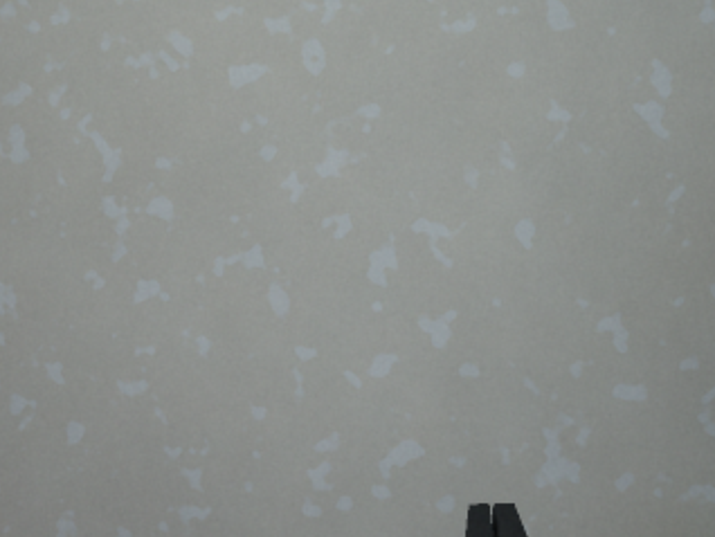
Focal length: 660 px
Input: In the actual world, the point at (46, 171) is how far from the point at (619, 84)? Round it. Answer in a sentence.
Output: That's roughly 6 inches.
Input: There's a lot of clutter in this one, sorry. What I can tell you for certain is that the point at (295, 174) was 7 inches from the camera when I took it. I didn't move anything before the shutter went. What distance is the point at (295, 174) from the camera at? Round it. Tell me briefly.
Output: Using the given value, 7 inches.
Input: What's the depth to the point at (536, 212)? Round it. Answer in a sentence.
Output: The depth is 6 inches.
